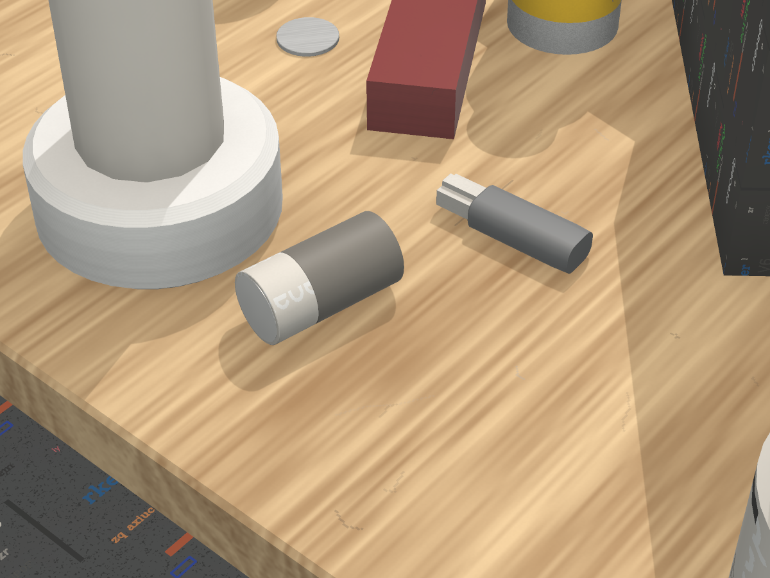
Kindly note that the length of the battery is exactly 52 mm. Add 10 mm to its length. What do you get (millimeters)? That comes to 62 mm.
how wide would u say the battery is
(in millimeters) The battery measures 24 mm across.
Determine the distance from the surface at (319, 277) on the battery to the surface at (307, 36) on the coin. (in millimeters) The straight-line distance between the surface at (319, 277) on the battery and the surface at (307, 36) on the coin is 157 mm.
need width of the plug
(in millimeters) The physical width of the plug comes out to 16 mm.
